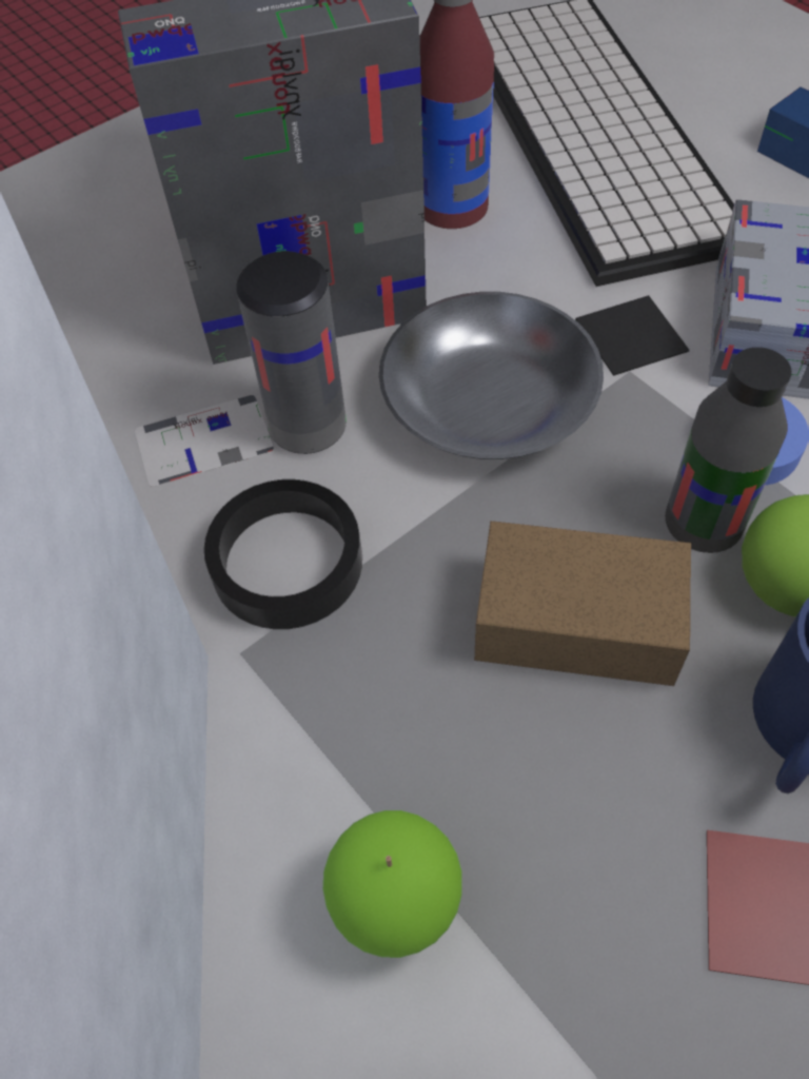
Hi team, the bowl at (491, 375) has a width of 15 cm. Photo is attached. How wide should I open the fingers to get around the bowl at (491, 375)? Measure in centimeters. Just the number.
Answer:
15
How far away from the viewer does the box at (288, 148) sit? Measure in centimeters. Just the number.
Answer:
60.1
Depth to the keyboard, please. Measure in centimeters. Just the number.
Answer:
82.5
